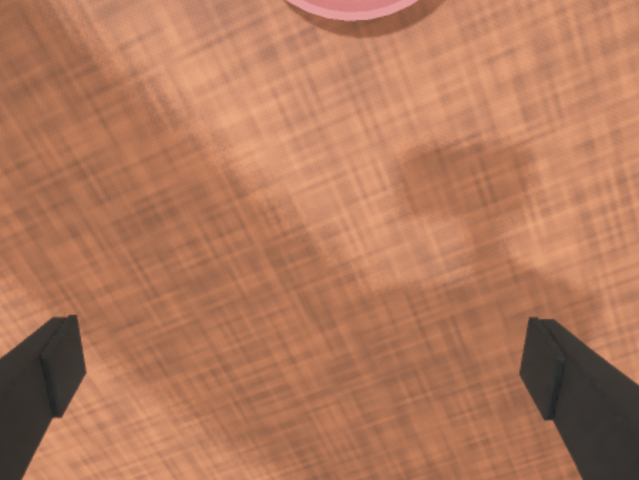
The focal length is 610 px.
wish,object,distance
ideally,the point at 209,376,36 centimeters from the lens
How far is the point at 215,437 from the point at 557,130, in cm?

24.5 centimeters.

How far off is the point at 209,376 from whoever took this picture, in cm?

33.2 centimeters.

